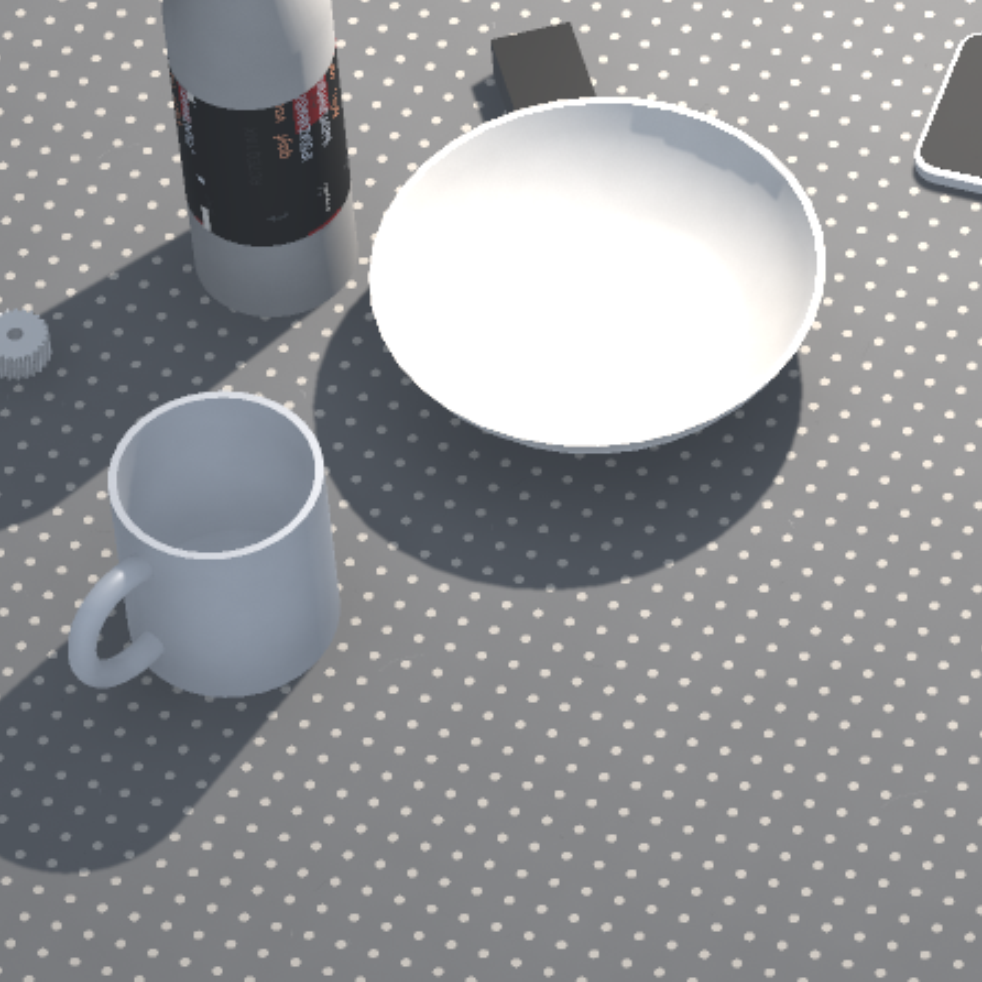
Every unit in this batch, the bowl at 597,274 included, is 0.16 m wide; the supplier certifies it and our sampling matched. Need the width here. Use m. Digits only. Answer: 0.16
